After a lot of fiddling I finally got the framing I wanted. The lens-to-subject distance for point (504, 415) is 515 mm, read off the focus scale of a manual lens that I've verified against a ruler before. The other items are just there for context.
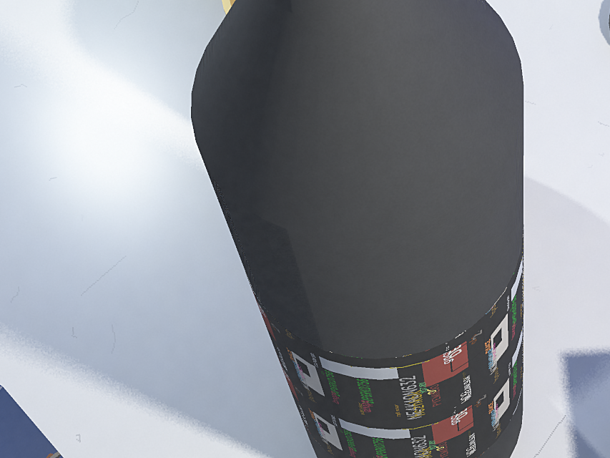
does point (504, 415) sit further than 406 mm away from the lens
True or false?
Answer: true
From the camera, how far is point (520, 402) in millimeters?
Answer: The camera is 541 mm from point (520, 402).
